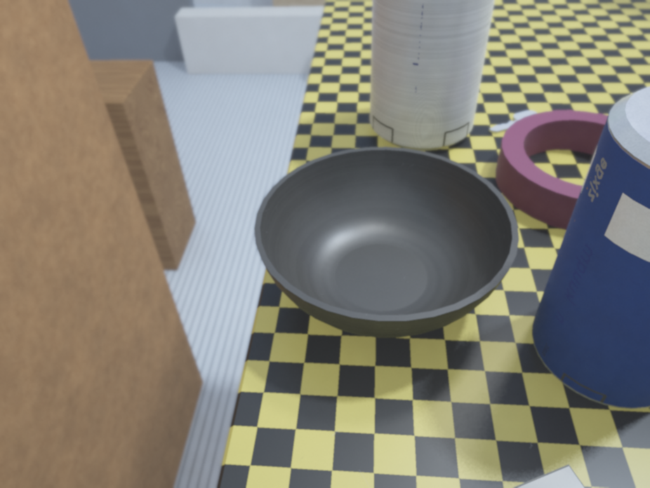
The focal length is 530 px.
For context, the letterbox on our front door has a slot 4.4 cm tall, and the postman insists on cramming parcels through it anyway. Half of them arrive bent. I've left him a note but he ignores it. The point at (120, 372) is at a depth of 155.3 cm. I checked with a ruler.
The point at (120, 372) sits 155.3 cm from the camera.
